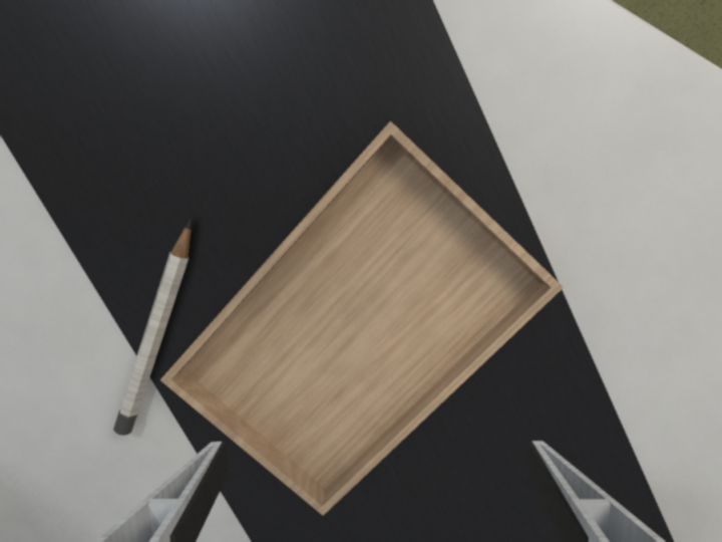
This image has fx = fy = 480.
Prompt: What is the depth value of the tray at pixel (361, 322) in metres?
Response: 0.258 m

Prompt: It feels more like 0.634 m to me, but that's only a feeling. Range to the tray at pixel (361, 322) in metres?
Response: 0.258 m

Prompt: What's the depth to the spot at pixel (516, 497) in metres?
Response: 0.278 m

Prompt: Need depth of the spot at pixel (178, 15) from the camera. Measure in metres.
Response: 0.235 m

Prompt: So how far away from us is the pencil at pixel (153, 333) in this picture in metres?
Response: 0.258 m

